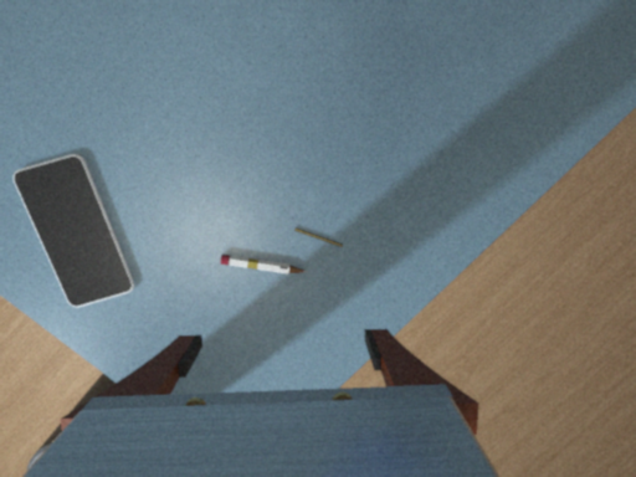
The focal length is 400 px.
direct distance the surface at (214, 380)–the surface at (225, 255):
5.7 inches
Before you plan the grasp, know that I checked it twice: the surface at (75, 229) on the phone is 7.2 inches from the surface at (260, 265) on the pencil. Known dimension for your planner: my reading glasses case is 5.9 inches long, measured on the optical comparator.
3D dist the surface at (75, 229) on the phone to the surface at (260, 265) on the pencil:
7.2 inches
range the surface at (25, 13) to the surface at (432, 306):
53.4 inches
